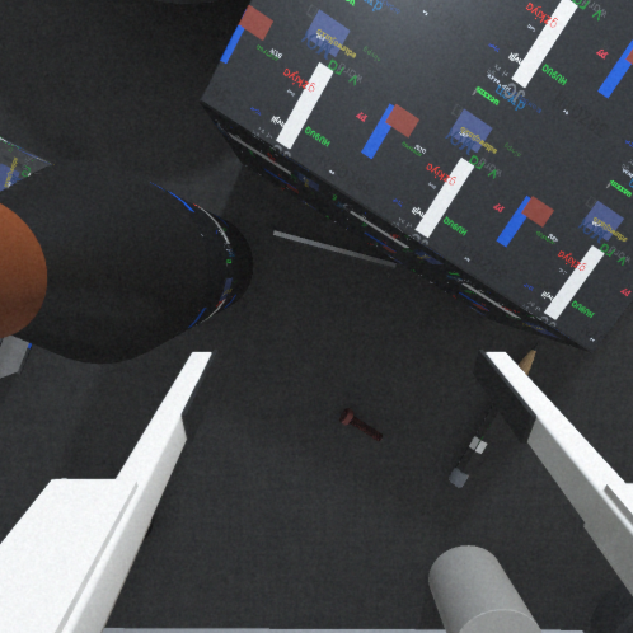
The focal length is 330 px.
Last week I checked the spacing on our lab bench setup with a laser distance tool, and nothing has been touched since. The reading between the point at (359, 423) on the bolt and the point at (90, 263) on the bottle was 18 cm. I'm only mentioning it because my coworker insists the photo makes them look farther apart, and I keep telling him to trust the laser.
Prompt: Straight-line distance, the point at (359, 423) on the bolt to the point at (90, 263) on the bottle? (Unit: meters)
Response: 0.18 m

